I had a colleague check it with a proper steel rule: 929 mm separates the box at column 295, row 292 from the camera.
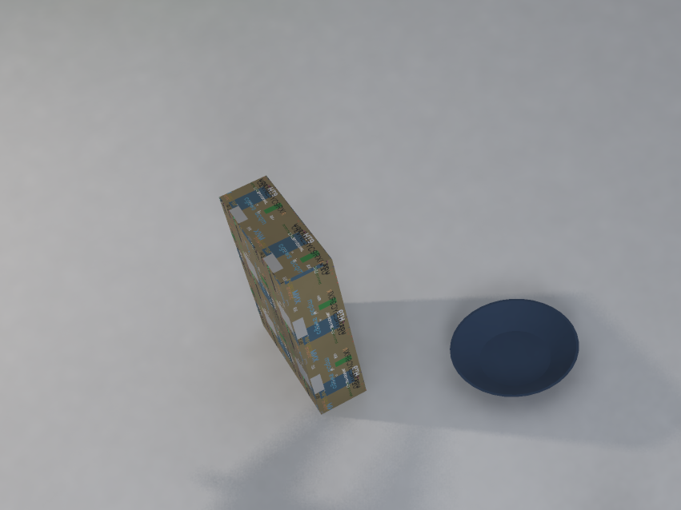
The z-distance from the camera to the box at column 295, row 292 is 929 mm.
